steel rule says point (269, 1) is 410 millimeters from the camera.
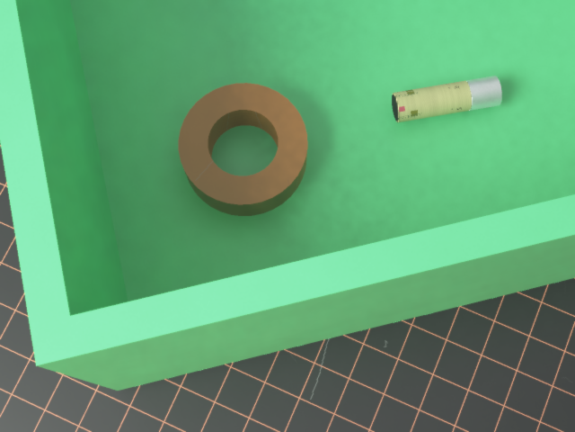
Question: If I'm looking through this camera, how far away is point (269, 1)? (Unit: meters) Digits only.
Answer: 0.41

